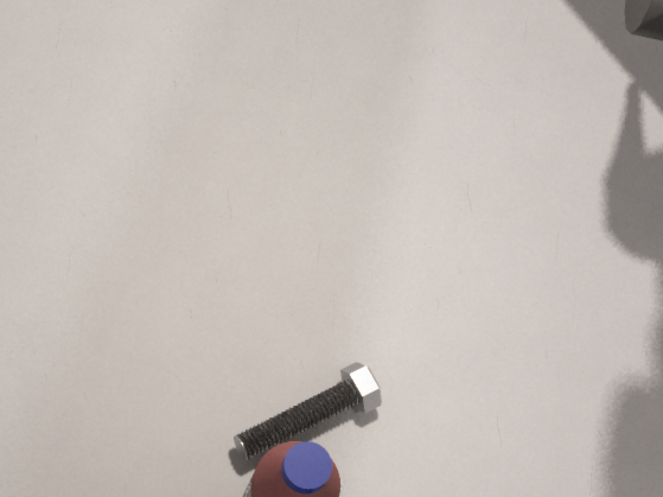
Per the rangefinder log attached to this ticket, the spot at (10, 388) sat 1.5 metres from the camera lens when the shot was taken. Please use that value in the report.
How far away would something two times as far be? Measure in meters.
It works out to 3 metres.
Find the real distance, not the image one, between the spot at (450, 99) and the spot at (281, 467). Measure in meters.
0.453 metres
